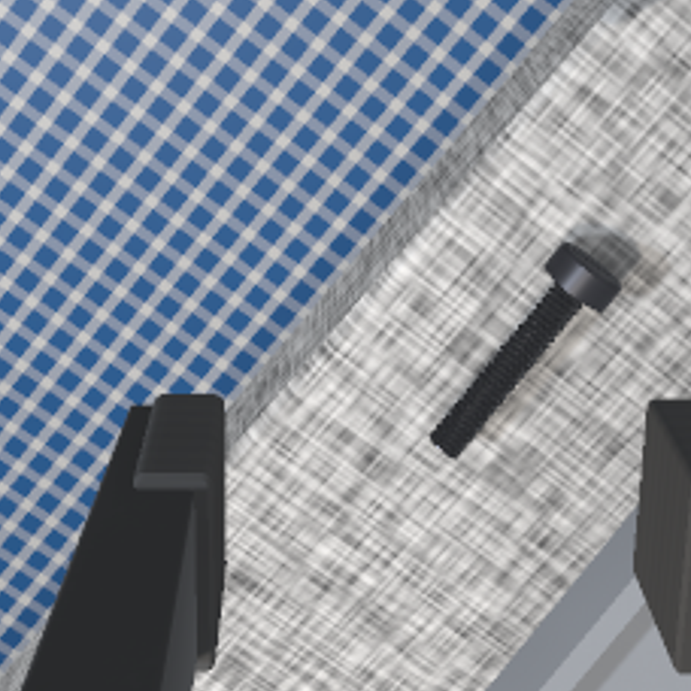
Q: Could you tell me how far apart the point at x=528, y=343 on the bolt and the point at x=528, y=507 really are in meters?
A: 0.045
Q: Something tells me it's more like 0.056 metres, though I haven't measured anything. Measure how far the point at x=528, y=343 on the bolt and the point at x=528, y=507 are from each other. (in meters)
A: 0.045
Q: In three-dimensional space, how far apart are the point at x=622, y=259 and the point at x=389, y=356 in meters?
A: 0.053
